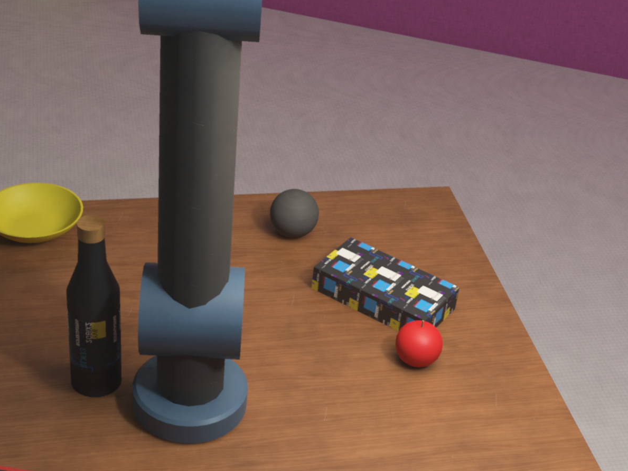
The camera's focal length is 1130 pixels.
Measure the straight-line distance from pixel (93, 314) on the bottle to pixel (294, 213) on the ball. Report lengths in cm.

Around 41 centimeters.

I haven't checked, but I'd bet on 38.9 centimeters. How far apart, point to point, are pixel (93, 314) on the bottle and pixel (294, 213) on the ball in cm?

I'd say 41 centimeters.

